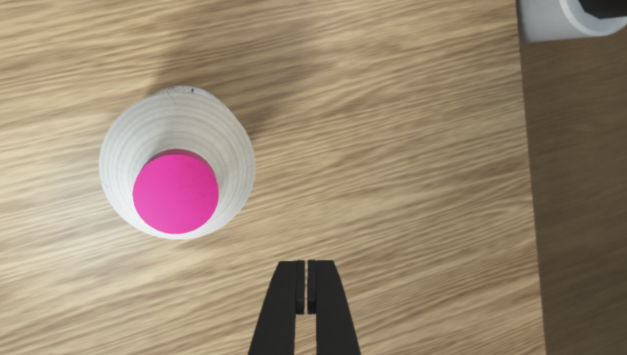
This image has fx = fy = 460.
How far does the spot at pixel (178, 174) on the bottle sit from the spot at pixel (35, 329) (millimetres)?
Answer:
239 millimeters
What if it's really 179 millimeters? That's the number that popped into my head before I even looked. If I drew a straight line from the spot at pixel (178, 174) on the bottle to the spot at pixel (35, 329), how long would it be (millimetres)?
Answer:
239 millimeters
